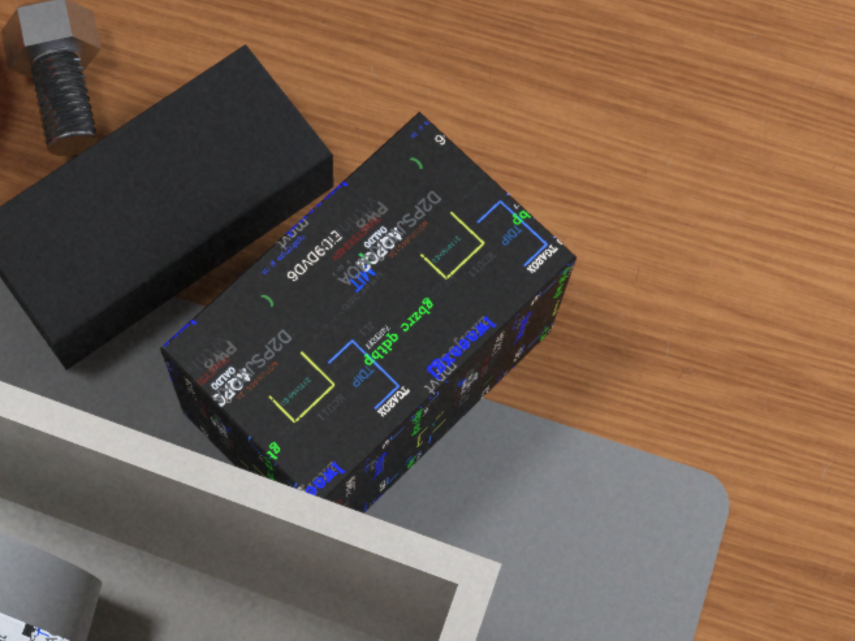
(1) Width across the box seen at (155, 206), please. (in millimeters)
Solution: 62 millimeters.
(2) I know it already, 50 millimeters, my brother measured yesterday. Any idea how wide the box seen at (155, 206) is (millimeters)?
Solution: 50 millimeters.
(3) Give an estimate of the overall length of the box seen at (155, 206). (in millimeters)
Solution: 99 millimeters.
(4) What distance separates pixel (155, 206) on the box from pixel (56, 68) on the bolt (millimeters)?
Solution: 59 millimeters.
